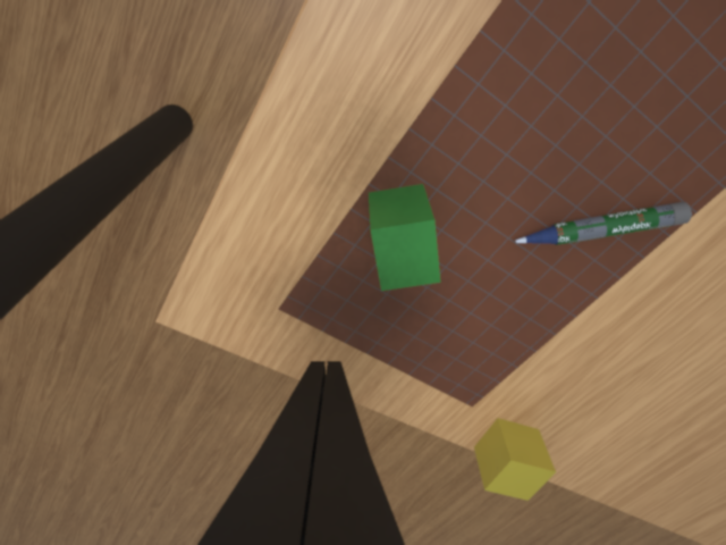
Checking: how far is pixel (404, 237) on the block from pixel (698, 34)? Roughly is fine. about 25 cm
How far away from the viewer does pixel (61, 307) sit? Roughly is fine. about 150 cm
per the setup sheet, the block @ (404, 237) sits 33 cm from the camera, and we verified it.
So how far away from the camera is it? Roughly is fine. 33 cm
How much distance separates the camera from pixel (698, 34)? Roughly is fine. about 32 cm
